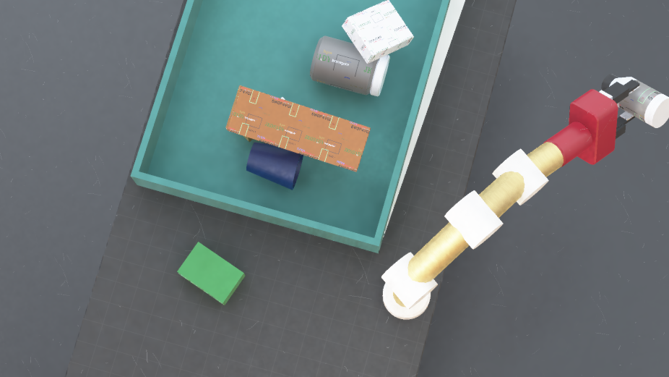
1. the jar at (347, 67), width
0.07 meters
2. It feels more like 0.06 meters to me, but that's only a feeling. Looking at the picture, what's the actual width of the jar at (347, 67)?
0.07 meters
